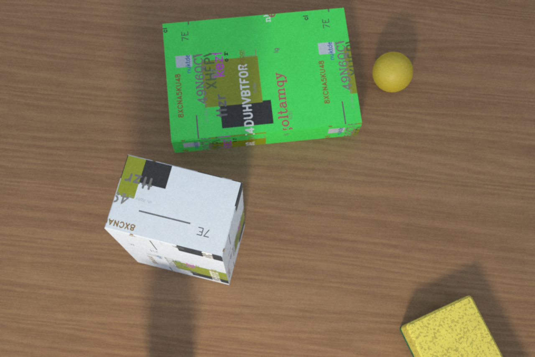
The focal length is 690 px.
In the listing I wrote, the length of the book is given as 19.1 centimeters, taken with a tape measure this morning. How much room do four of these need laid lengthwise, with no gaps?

76.4 centimeters.

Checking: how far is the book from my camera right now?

70.1 centimeters.

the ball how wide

4.1 centimeters.

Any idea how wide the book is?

13.6 centimeters.

